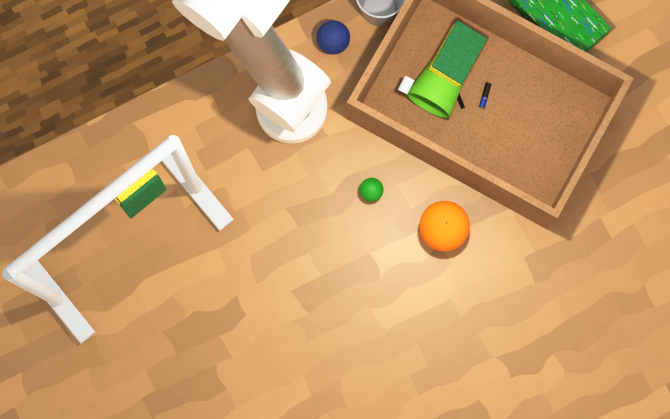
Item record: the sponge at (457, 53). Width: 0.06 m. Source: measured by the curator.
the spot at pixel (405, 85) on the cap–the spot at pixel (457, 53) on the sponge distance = 0.1 m
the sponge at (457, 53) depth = 2.5 m
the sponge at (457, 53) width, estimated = 0.06 m
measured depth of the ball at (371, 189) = 2.53 m
